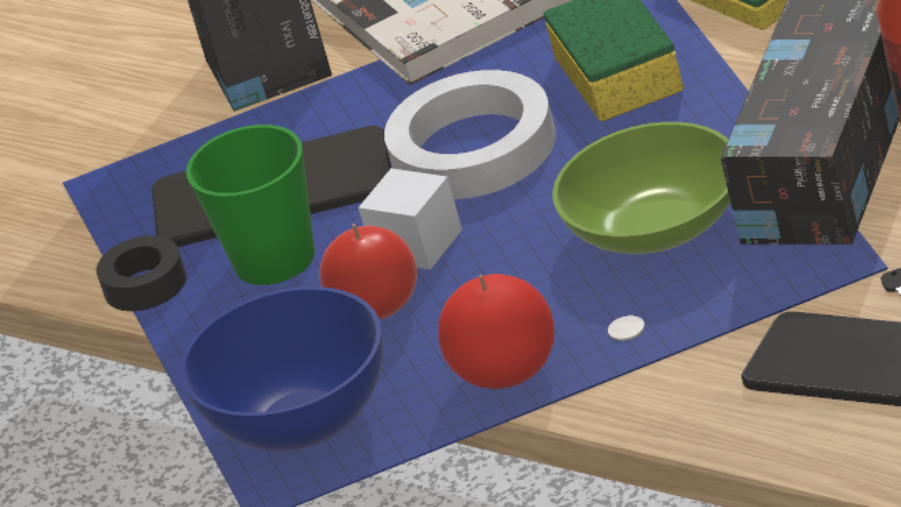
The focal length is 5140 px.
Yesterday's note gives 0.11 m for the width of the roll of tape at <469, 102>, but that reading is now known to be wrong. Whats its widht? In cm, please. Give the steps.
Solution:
Depth ≈ 330.2 cm
Edge pixels: (388, 155), (551, 114)
Size in pixels = √((551 − 388)² + (155 − 114)²) = 168 px
Physical size = depth × size in pixels / focal length = 330.2 × 168 / 5140 = 10.8 cm
